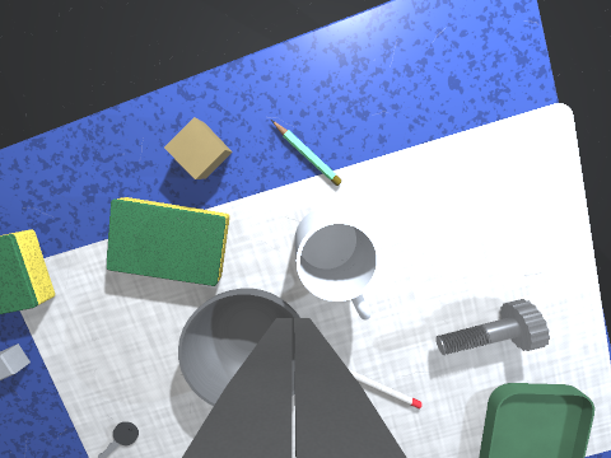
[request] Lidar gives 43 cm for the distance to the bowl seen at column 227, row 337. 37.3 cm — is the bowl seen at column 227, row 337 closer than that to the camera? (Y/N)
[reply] N
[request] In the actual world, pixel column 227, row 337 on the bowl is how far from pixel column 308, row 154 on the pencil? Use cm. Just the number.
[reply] 25
